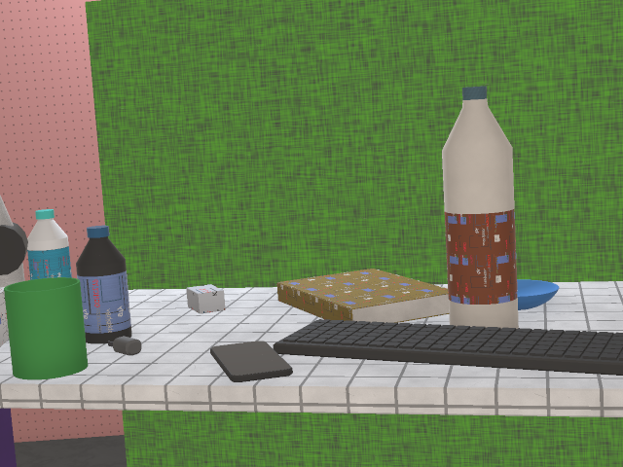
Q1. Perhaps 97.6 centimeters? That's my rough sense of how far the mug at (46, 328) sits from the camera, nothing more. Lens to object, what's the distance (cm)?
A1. about 119.3 centimeters

